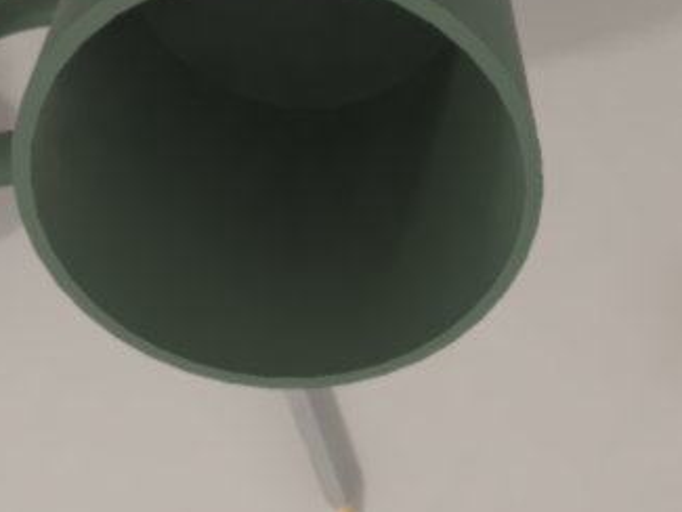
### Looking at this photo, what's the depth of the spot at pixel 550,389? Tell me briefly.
Maybe 37.8 cm.

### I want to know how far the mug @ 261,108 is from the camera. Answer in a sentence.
The camera is 30.7 cm from the mug @ 261,108.

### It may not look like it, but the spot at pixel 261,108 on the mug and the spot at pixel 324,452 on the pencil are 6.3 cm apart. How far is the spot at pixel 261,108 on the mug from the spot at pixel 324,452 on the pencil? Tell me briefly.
6.3 cm

